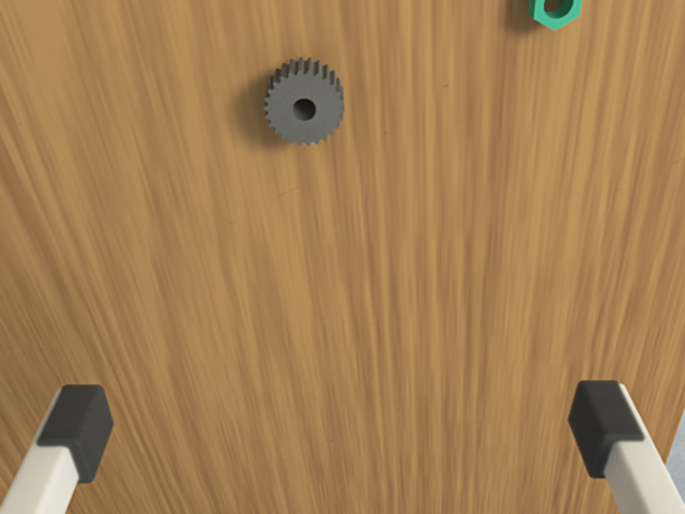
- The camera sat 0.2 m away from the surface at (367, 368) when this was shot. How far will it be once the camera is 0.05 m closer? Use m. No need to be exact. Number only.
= 0.15
